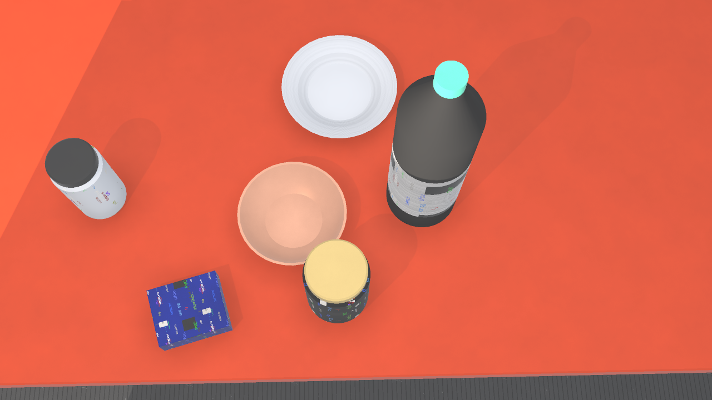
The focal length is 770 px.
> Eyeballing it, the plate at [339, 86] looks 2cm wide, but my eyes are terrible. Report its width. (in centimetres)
15
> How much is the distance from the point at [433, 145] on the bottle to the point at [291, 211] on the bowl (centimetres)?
28.3
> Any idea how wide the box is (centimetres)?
8.5
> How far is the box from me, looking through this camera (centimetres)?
89.3
